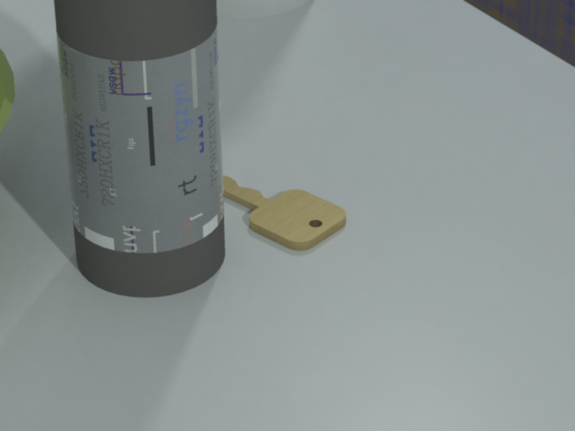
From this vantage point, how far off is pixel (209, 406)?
around 48.3 centimetres
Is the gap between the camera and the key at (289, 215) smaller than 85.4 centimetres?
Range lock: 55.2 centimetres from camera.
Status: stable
yes
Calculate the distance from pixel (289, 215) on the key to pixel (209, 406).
around 8.7 centimetres
